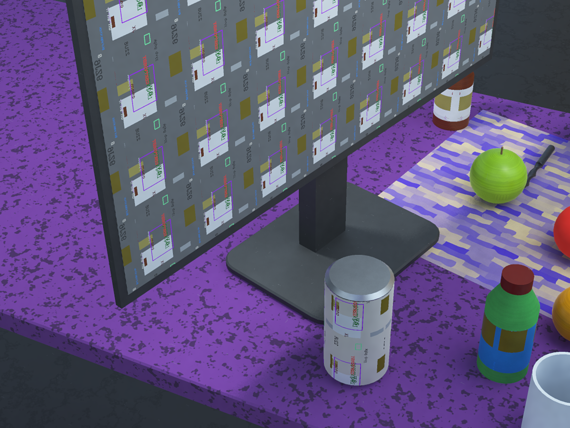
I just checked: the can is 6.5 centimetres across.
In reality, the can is 6.5 centimetres wide.
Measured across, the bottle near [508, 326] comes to 5 centimetres.
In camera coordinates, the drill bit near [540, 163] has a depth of 125.5 centimetres.
